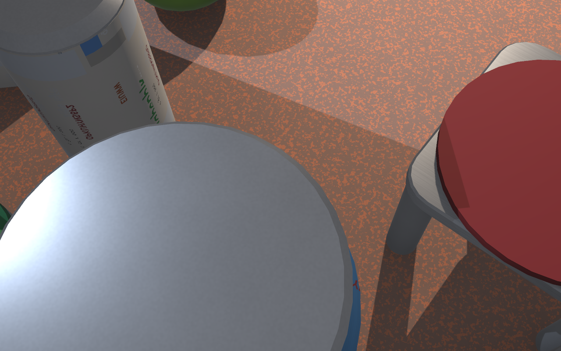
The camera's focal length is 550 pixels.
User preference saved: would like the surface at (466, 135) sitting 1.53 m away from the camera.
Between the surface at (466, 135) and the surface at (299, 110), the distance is 0.12 m.
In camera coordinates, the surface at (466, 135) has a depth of 0.23 m.
